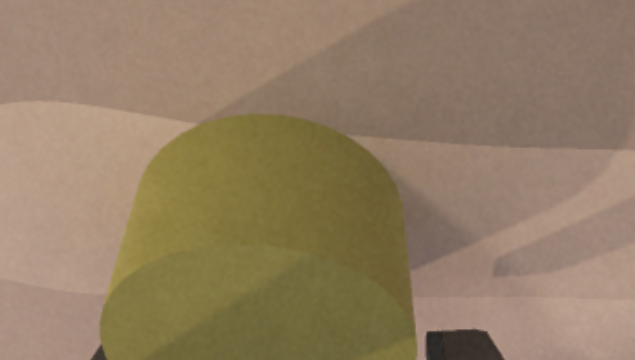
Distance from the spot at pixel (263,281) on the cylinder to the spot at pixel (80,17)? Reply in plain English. 3.9 cm
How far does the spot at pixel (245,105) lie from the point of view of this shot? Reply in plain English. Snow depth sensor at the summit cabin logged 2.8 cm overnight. I'd estimate 9.5 cm.
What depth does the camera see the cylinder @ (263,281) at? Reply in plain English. The cylinder @ (263,281) sits about 8.1 cm away.
